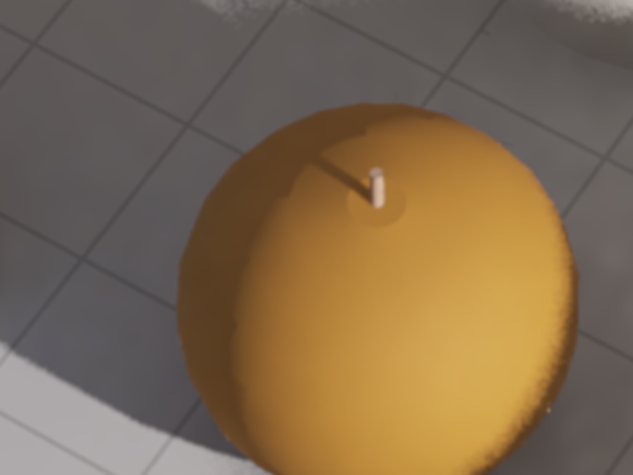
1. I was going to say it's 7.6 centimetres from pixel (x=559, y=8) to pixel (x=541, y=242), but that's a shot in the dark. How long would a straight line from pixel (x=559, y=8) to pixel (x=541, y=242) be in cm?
10.4
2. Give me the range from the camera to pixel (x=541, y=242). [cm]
89.2
